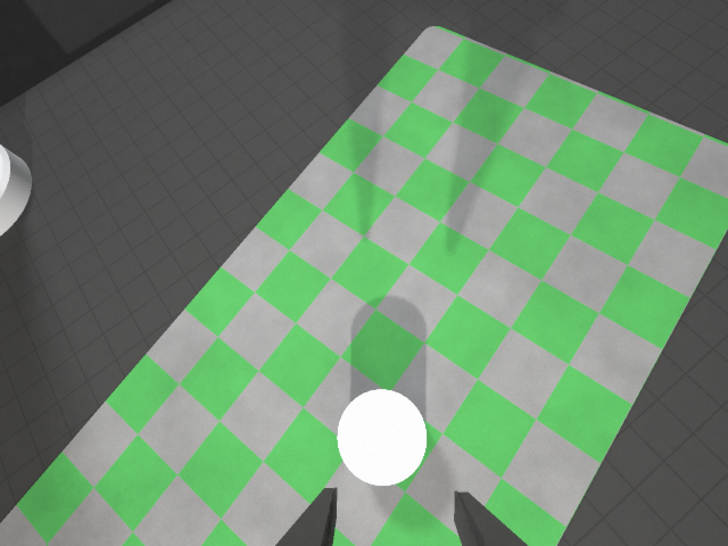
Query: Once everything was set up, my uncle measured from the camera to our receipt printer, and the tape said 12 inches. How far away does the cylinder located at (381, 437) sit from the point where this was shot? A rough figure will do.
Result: ~8 inches
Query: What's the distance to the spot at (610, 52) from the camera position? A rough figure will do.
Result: ~12 inches
